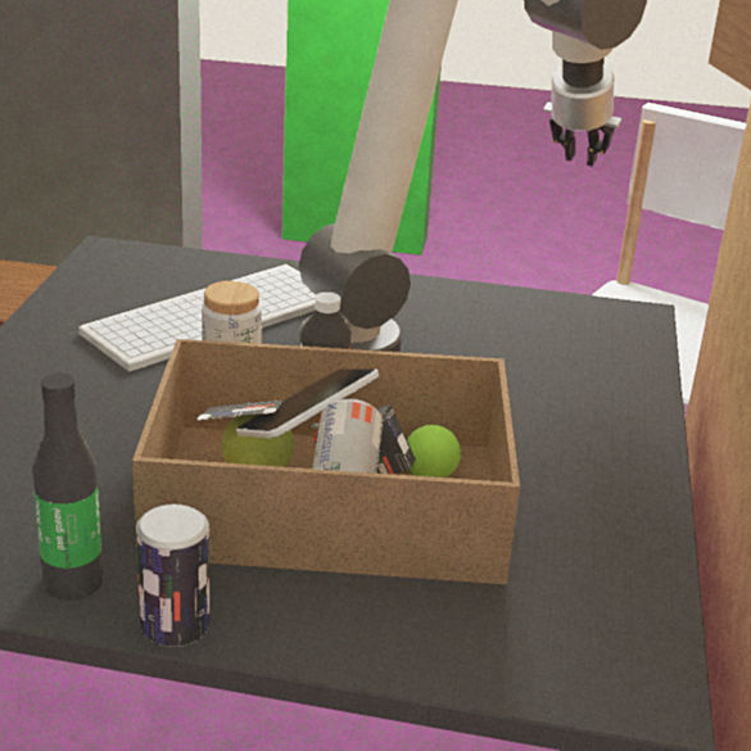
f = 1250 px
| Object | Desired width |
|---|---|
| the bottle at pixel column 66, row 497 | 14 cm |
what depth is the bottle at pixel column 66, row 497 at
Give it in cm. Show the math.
Real size ≈ 5.8 cm
Endpoints: (33, 489), (96, 484)
Apparent size = √((96 − 33)² + (489 − 484)²) = 63 px
Distance from the camera = focal length × real size / apparent size = 1250 × 5.8 / 63 = 115.1 cm
